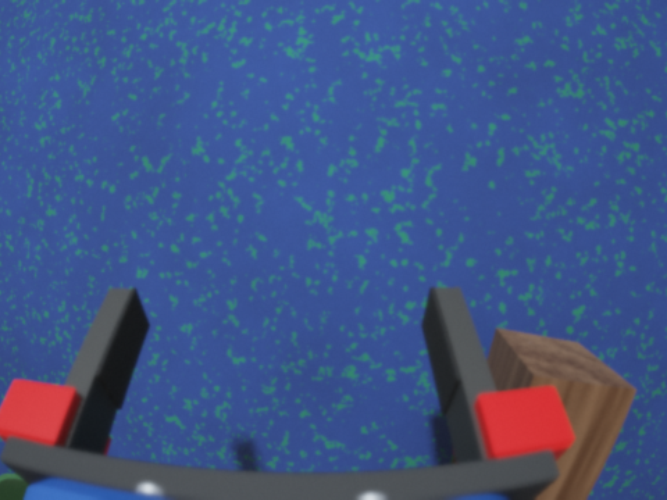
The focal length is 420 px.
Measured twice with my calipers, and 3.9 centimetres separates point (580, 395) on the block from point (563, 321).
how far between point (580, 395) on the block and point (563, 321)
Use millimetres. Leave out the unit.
39

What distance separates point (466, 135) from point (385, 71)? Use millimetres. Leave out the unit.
29

